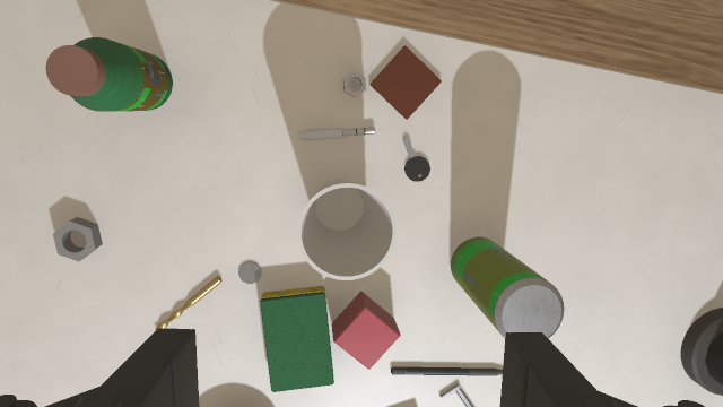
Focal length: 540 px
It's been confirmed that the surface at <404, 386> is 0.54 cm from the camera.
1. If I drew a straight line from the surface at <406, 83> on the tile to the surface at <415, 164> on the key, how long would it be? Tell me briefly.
Roughly 0.074 m.
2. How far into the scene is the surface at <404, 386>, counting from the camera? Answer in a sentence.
I think there's been a mix-up: it looks like 0.54 m, not 0.54 cm.
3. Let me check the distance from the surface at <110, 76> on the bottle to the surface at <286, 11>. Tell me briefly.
0.175 m or so.
